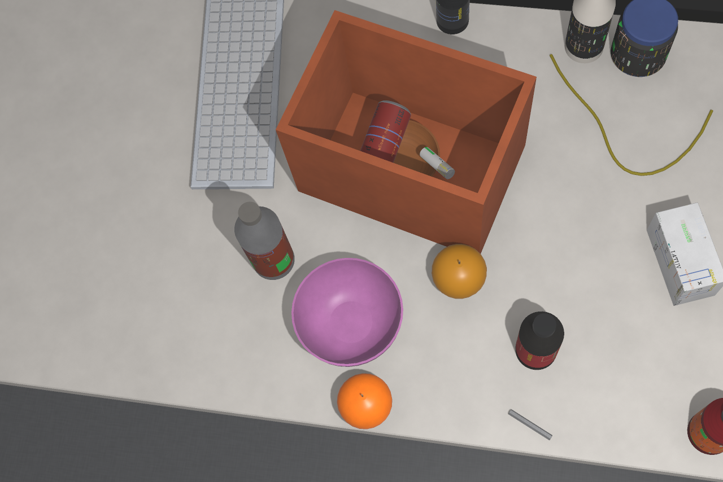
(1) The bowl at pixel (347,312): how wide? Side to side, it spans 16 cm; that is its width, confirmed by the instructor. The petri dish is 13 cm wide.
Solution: 16 cm
